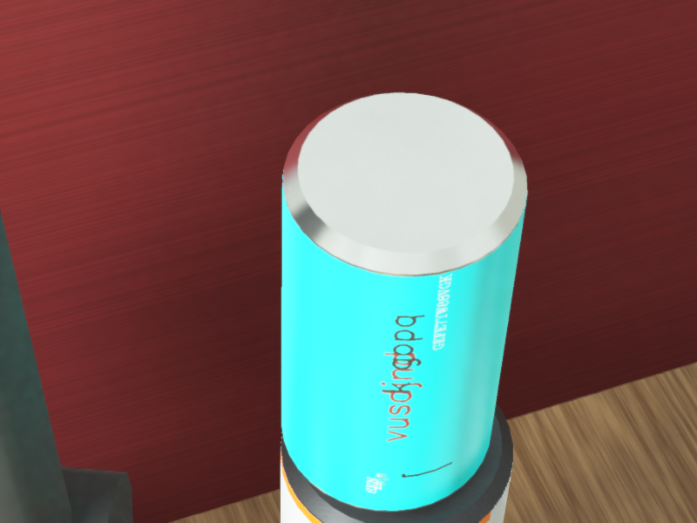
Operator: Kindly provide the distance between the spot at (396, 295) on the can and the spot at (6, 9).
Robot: Just about 13.4in.
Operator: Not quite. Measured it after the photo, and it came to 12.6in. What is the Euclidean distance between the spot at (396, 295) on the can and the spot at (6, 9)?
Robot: Using the given value, 12.6in.
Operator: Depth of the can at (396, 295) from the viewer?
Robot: Depth: 18.4in.
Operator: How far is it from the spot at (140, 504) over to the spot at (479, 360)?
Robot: Straight line: 21.8in.
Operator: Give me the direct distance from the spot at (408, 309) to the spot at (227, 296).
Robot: 17.8in
